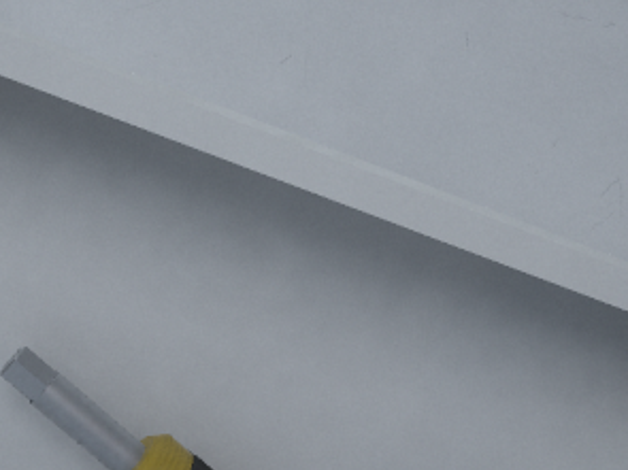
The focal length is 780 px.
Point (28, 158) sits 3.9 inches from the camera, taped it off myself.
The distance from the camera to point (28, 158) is 3.9 inches.
